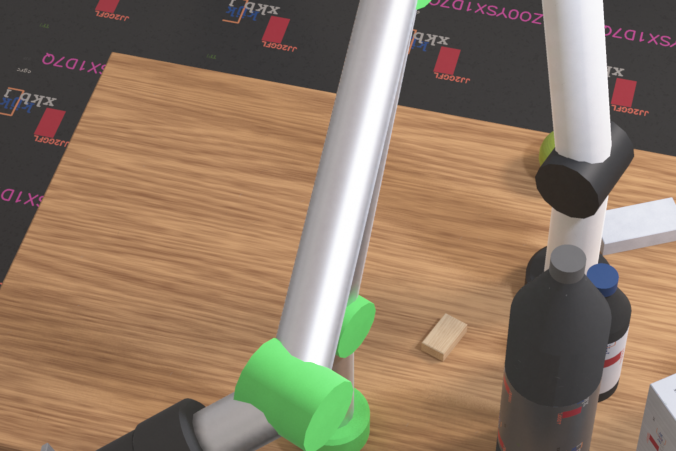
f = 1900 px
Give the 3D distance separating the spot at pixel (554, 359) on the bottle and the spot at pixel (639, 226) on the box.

0.4 m

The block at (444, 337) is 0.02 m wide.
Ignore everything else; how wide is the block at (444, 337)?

0.02 m

